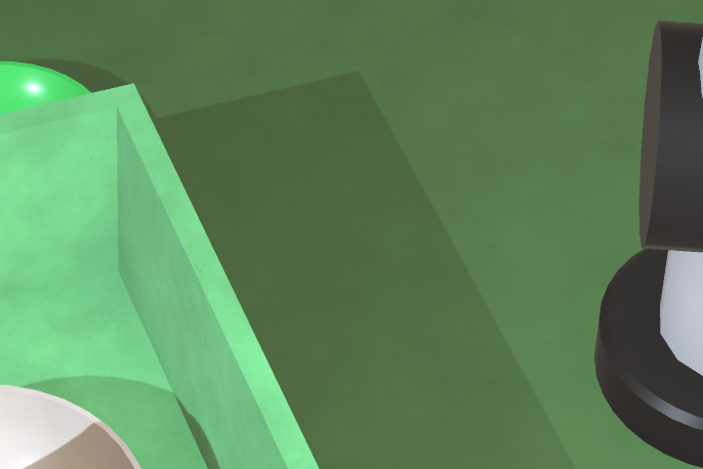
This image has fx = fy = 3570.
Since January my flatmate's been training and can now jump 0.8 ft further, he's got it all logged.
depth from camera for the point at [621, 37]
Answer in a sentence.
The z-distance from the camera to the point at [621, 37] is 6.4 ft.
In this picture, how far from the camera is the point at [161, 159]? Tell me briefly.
The camera depth at the point at [161, 159] is 5.6 ft.
